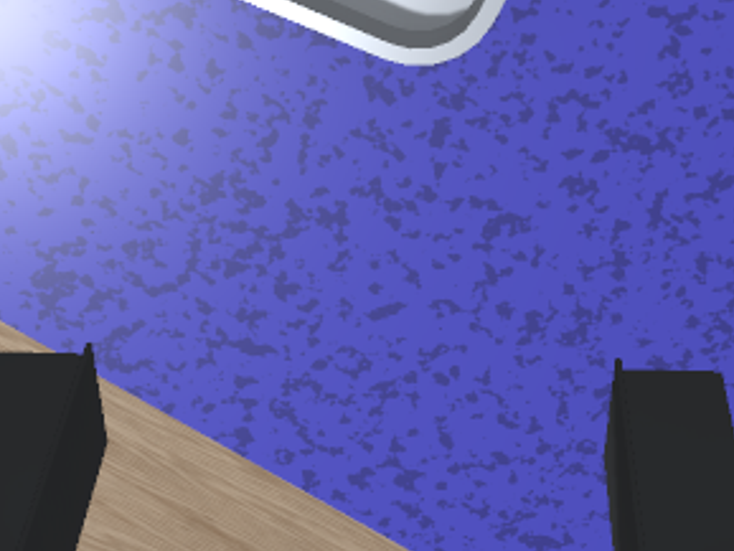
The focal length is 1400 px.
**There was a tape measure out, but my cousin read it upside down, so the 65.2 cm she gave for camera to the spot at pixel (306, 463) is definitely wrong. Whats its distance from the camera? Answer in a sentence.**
The spot at pixel (306, 463) sits about 49.6 cm away.

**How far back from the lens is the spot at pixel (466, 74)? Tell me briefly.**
40.3 cm.

